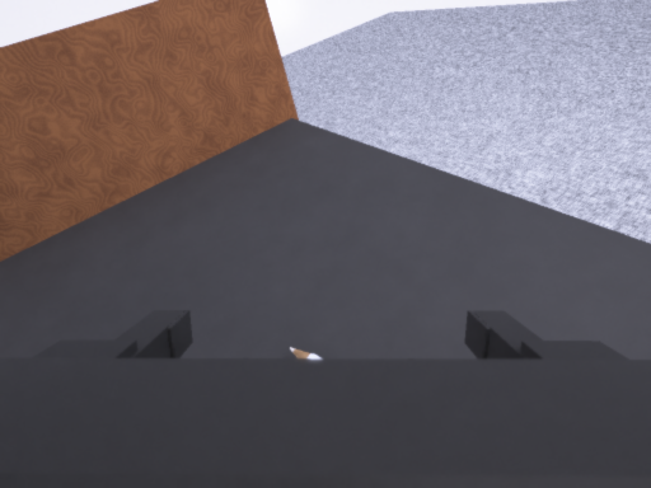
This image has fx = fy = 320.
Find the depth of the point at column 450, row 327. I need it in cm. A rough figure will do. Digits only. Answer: 21
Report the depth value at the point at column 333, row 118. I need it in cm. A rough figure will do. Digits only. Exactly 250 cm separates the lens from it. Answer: 250
